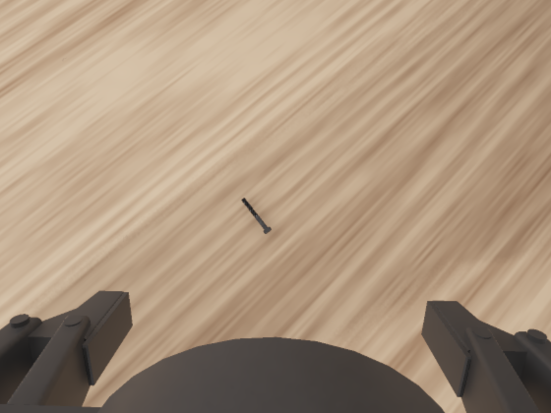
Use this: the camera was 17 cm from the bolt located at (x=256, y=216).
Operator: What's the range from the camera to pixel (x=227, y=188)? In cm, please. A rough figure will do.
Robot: That's 18 cm.
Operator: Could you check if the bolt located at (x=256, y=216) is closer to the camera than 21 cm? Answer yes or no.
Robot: Yes
